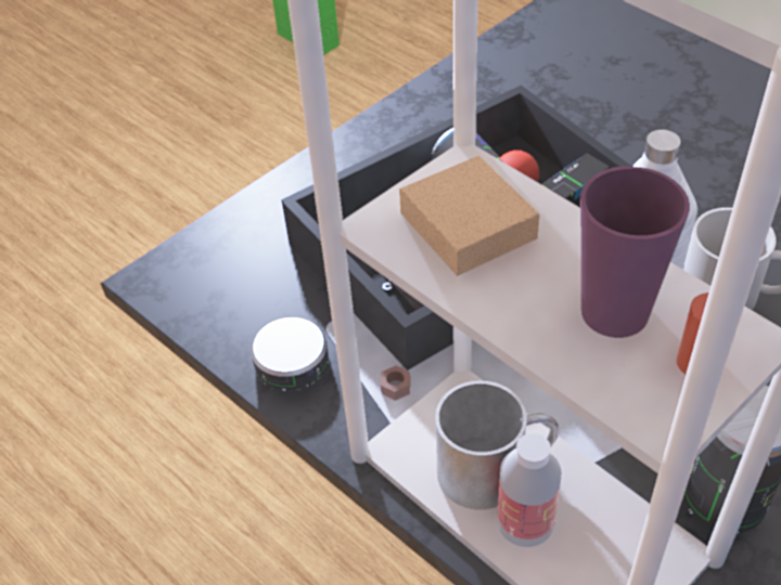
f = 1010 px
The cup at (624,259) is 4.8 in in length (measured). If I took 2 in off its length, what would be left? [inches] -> Going by the figure you gave, it's 2.8 in.
